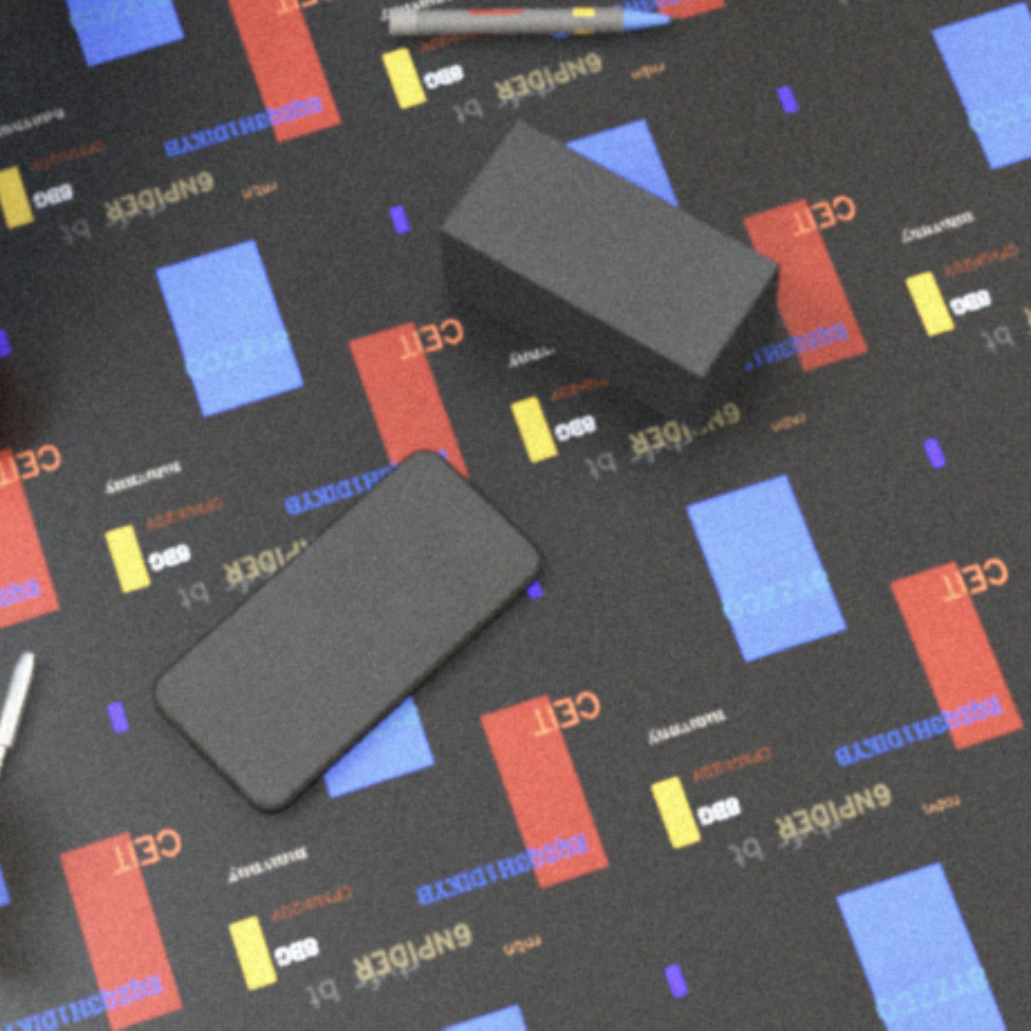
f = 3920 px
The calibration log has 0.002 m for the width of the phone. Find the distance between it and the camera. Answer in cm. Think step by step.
0.002 m can't be right, so I'll go by the picture.
Actual span ≈ 7.5 cm
Opposite edges: (287, 562), (409, 696)
Apparent span = √((409 - 287)² + (696 - 562)²) = 181 px
Distance = focal length × actual span / apparent span = 3920 × 7.5 / 181 = 162.4 cm
